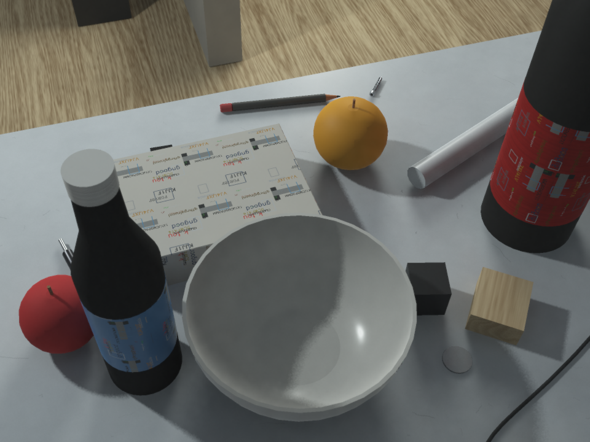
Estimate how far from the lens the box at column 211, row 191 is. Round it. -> approximately 64 cm
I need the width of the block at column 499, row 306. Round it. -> approximately 5 cm
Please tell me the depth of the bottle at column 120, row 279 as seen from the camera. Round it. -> approximately 45 cm
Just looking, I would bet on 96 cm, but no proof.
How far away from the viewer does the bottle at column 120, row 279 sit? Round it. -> approximately 45 cm
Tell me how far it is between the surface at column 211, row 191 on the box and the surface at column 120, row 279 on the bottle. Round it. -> approximately 21 cm
